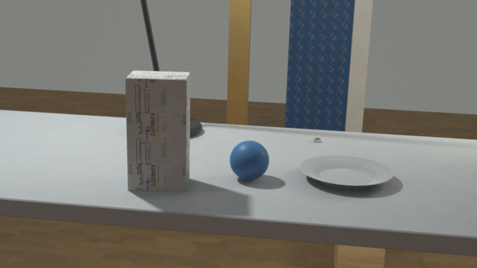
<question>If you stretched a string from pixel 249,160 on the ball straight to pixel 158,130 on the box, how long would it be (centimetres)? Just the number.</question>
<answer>15.9</answer>
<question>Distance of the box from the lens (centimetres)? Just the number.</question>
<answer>96.5</answer>
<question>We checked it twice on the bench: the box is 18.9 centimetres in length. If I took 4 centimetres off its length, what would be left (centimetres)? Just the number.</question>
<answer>14.9</answer>
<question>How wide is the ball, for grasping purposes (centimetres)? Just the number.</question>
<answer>6.5</answer>
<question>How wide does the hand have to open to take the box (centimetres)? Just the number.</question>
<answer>9.7</answer>
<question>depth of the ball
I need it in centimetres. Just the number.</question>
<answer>101.6</answer>
